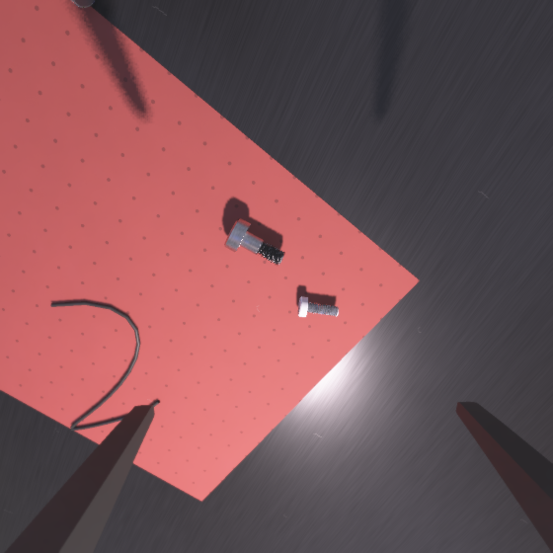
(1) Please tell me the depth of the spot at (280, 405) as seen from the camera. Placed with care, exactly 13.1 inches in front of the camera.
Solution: 13.1 inches
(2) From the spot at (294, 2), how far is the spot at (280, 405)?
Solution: around 14.6 inches
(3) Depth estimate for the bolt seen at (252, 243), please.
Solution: around 10 inches
